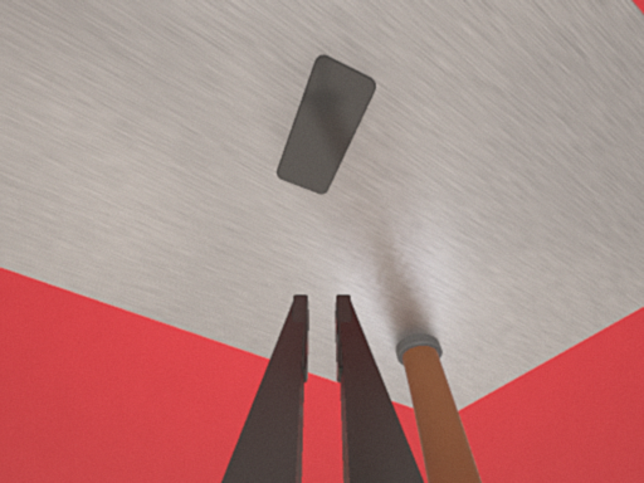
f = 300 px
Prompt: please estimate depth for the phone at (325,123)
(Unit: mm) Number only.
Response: 349

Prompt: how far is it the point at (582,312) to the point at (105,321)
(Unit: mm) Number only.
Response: 1830

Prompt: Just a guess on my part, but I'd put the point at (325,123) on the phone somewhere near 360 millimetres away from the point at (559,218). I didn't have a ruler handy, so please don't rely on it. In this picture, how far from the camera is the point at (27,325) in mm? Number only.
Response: 1488

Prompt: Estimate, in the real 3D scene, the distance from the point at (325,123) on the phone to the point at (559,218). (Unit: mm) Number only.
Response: 366

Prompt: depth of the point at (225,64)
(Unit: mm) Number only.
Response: 322

